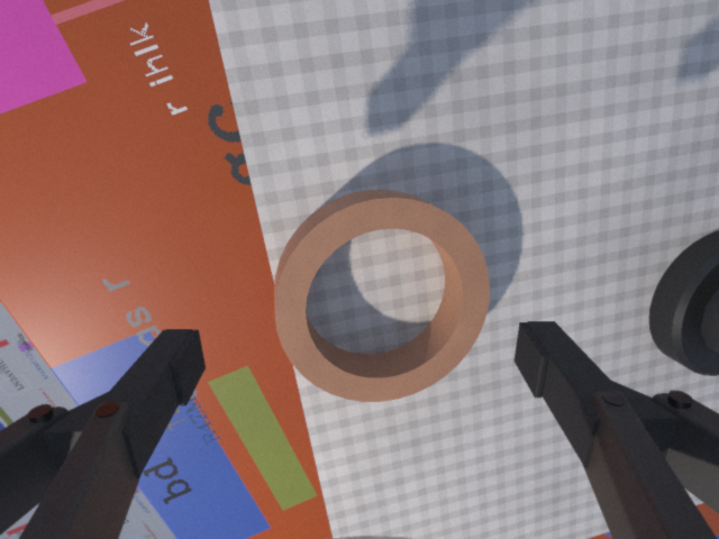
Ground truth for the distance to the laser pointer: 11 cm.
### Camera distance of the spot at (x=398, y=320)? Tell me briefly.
The camera is separated from the spot at (x=398, y=320) by 24 cm.

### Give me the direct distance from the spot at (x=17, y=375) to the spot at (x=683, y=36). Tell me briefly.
Measured in 3D, the distance from the spot at (x=17, y=375) to the spot at (x=683, y=36) is 145.9 cm.

